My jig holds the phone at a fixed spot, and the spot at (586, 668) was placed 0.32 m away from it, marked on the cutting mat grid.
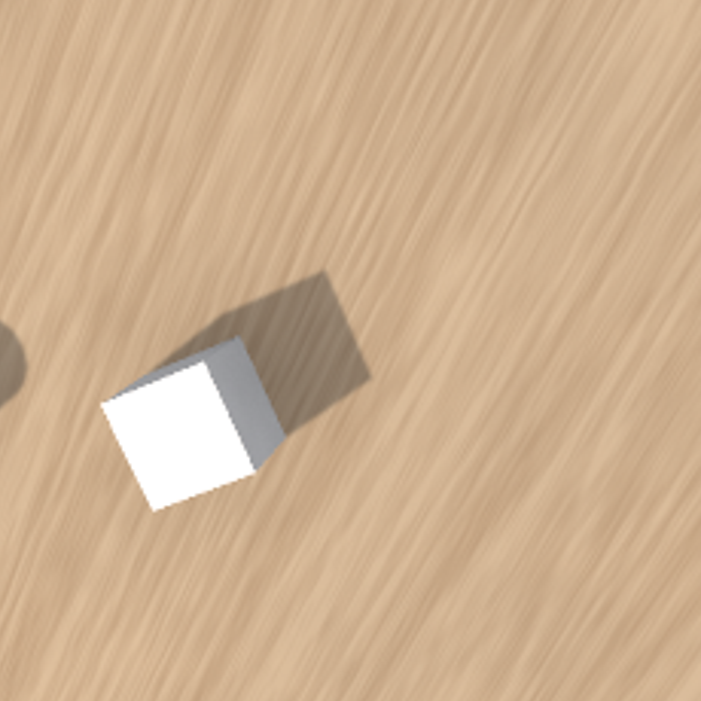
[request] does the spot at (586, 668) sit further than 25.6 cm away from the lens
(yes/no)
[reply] Yes.
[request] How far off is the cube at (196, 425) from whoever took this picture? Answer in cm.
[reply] Roughly 29.5 cm.
